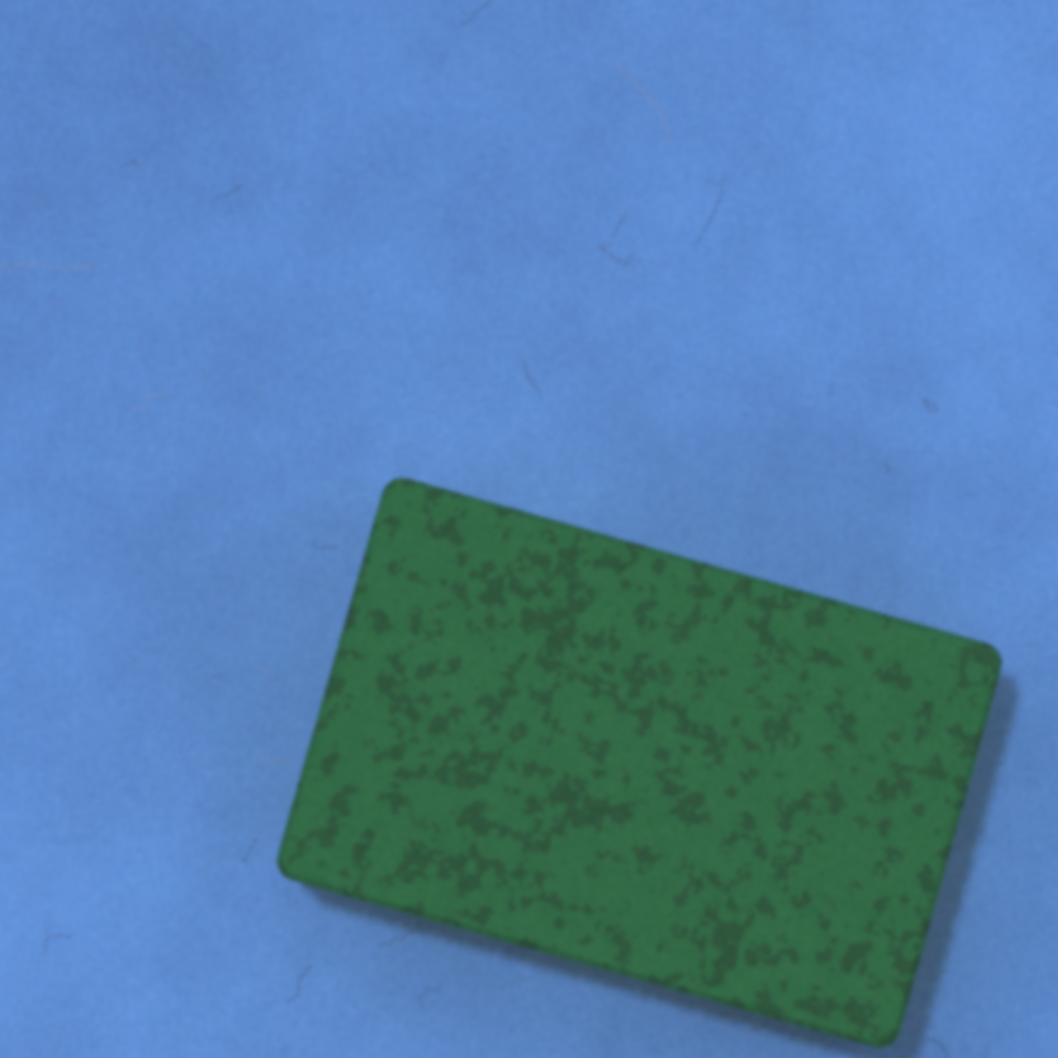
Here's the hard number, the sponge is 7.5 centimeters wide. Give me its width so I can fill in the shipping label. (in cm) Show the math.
Actual size ≈ 7.5 cm, as given
There's nothing to calculate: the width is 7.5 cm.
